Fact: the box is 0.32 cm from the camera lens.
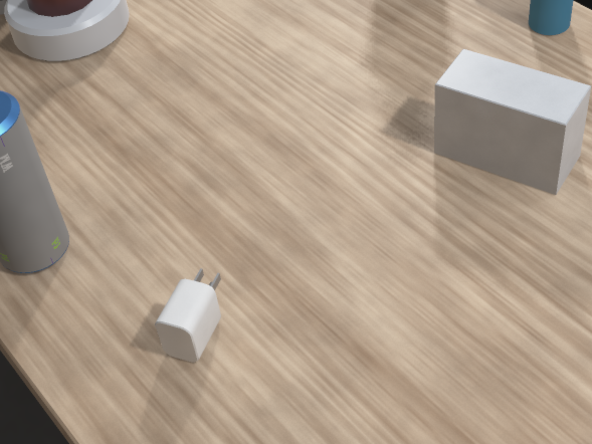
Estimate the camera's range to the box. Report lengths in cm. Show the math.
0.32 cm can't be right, so I'll go by the picture.
Physical size ≈ 10.7 cm
Edge pixels: (435, 100), (581, 142)
Apparent size = √((581 − 435)² + (142 − 100)²) = 152 px
Focal length ≈ 990 px
Depth = focal length × physical size / apparent size = 990 × 10.7 / 152 = 69.7 cm
